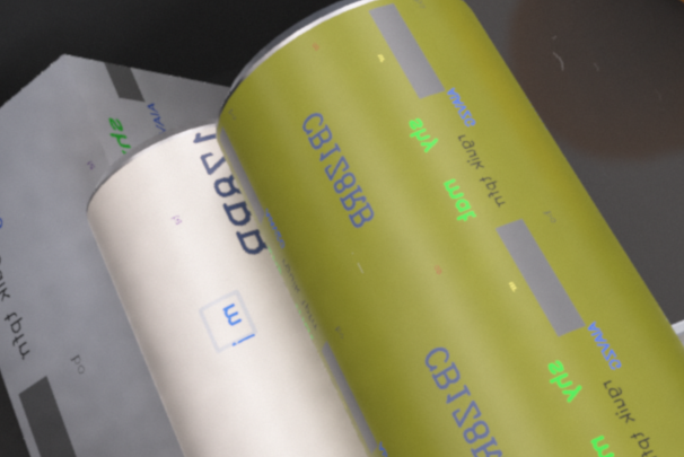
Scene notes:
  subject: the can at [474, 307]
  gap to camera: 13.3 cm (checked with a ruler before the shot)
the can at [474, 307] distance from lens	13.3 cm
